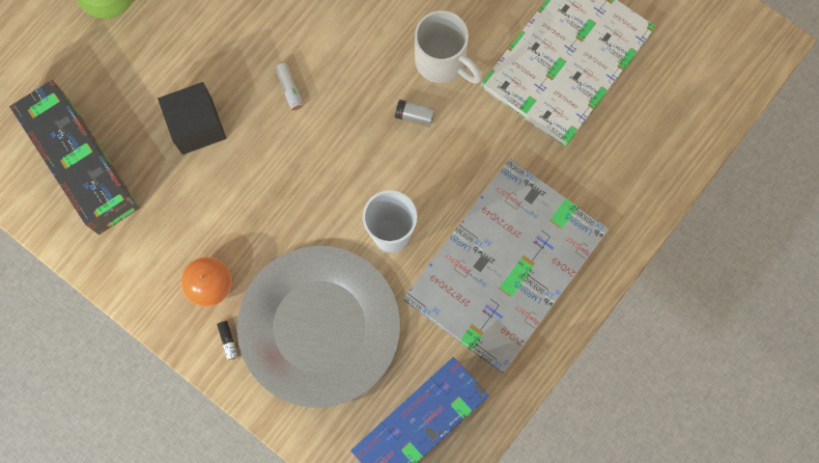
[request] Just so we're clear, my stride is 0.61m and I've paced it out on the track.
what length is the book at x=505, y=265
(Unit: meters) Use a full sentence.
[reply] The longest visible dimension of the book at x=505, y=265 is 0.24m.
